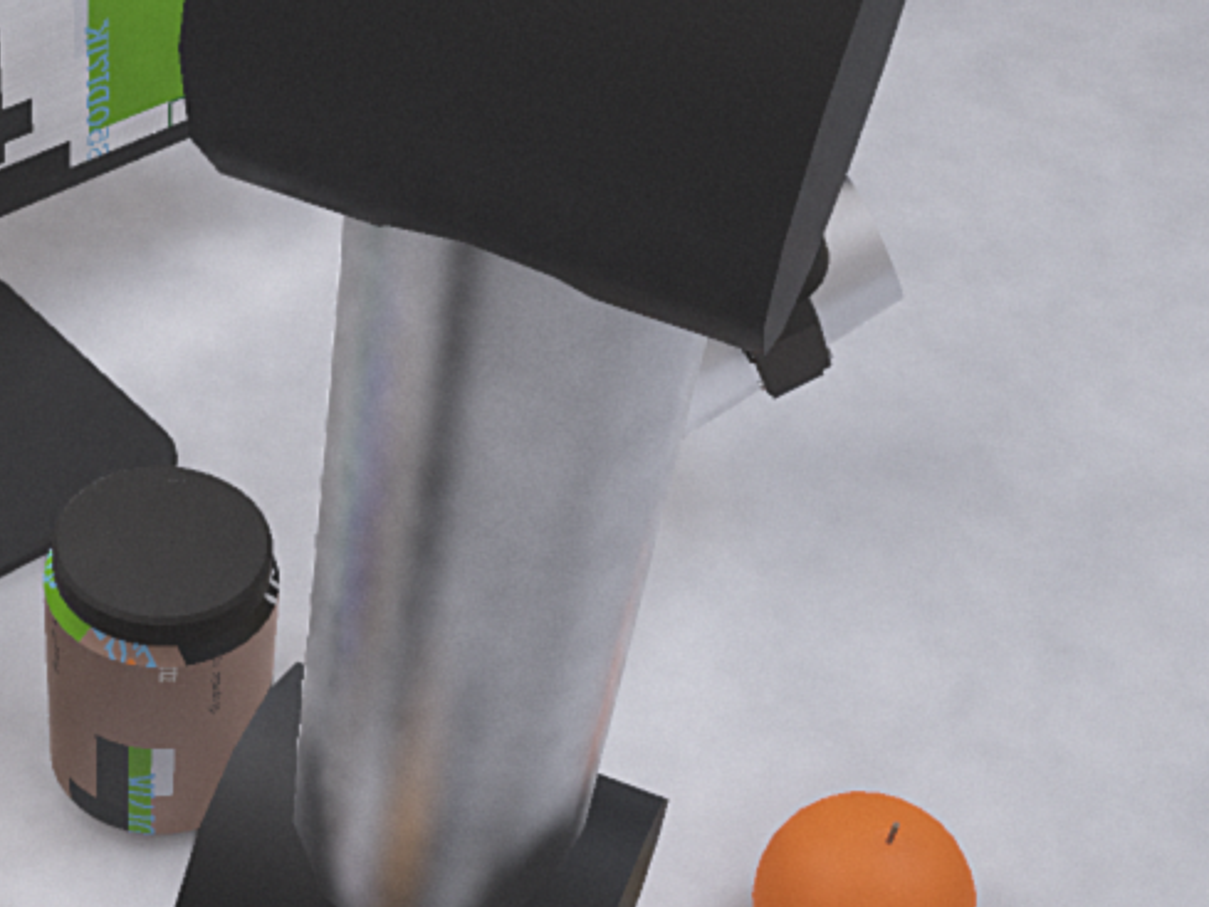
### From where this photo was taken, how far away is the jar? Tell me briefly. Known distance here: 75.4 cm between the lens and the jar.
75.4 cm from the camera.

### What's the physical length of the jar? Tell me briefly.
It's 13.8 cm long.

